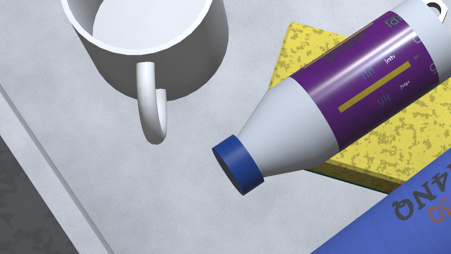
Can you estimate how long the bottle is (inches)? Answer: 5.4 in
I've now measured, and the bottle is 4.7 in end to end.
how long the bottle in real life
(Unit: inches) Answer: 4.7 in
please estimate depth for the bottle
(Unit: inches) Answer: 24.8 in
